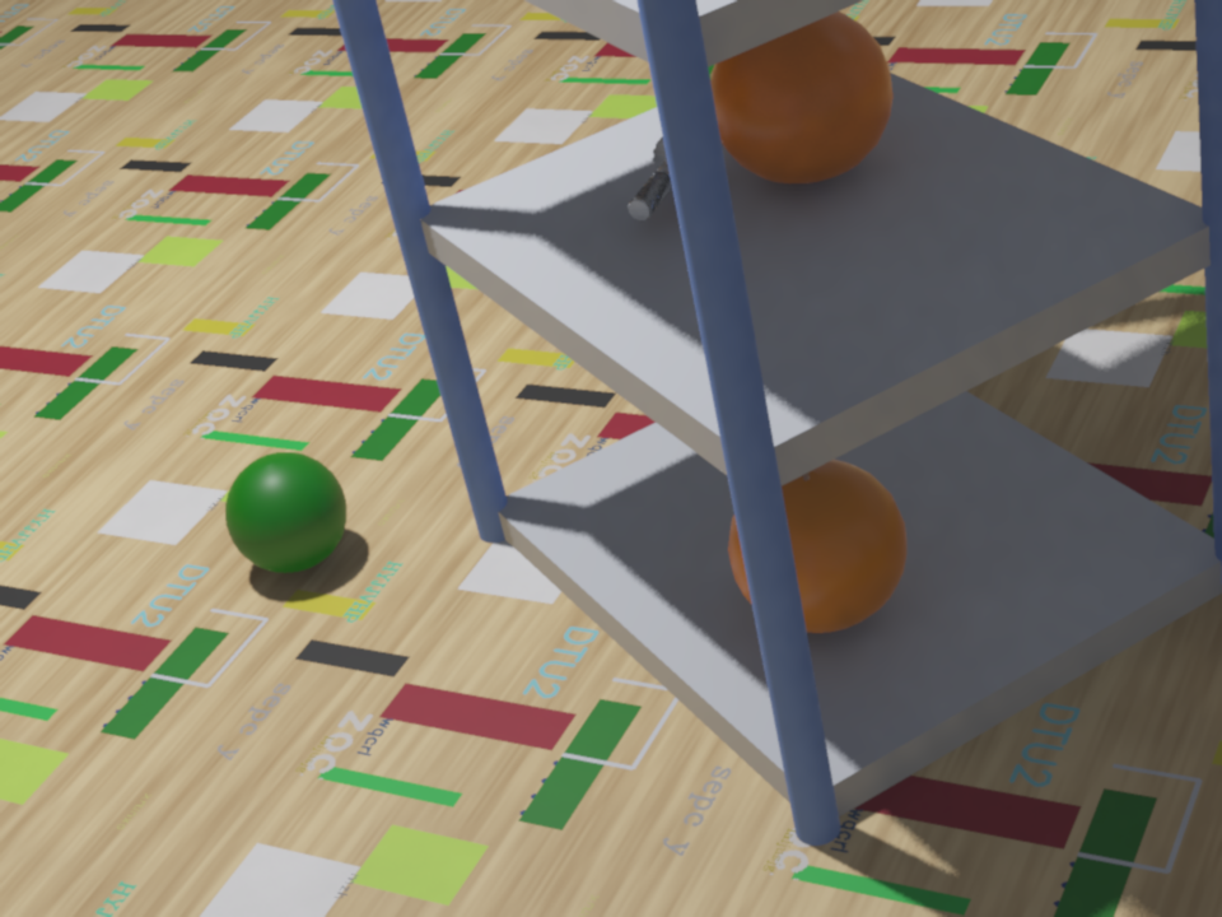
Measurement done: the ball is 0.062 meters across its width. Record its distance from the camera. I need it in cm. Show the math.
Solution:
Real size ≈ 6.2 cm (your figure)
Endpoints: (225, 512), (346, 512)
Apparent size = 346 − 225 = 121 px
Focal length ≈ 2120 px
Depth = focal length × real size ÷ apparent size = 2120 × 6.2 ÷ 121 = 108.6 cm
